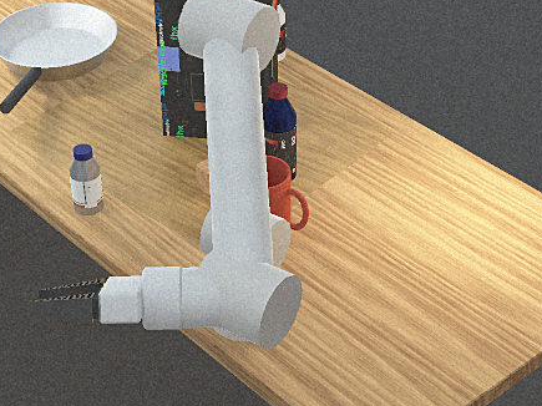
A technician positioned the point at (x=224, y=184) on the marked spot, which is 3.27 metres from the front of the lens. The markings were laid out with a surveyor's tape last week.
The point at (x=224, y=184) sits 3.27 metres from the camera.
